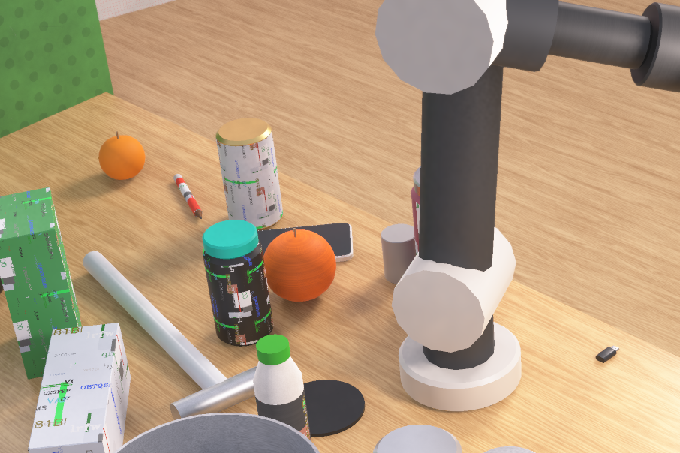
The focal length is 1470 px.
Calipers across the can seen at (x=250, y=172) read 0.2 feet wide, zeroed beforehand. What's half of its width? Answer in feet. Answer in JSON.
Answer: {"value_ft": 0.1}
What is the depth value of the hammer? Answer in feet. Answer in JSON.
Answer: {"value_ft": 4.7}
